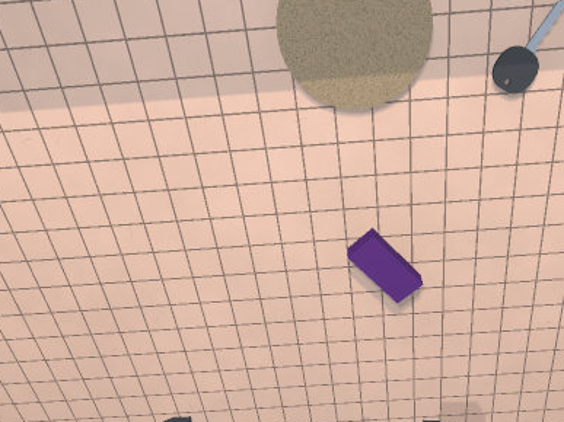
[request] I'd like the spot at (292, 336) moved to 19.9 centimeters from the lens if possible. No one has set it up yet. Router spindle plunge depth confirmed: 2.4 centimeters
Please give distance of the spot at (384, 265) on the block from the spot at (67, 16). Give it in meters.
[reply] ~0.264 m
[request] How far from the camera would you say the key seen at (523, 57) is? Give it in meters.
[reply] ~0.28 m
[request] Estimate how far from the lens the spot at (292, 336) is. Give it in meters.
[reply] ~0.401 m
